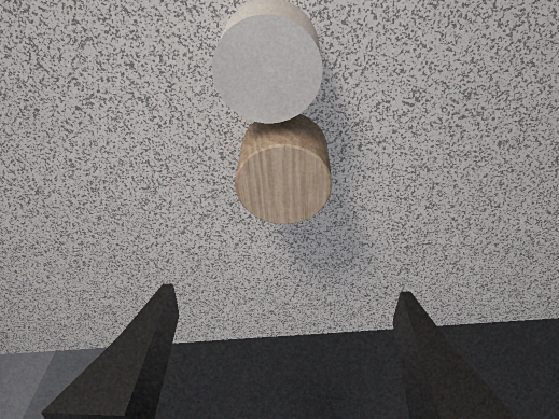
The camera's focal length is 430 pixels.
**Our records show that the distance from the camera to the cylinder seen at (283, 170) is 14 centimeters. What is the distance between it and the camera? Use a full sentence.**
The range from the camera to the cylinder seen at (283, 170) is 14 centimeters.

